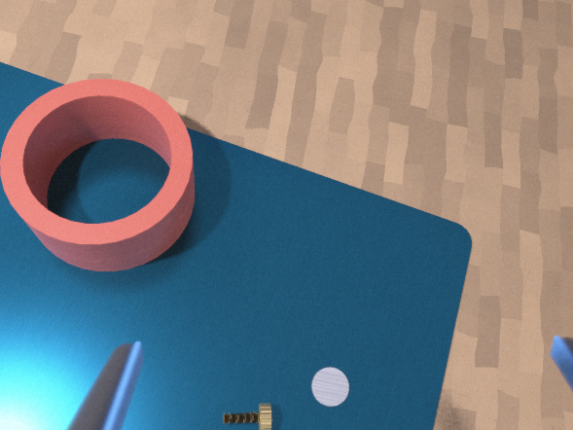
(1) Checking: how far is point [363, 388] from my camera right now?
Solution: roughly 32.7cm
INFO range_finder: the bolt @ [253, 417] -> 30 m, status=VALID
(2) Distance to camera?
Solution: I think there's been a mix-up: it looks like 30.5cm, not 30 m.
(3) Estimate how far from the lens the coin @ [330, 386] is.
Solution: roughly 32.3cm
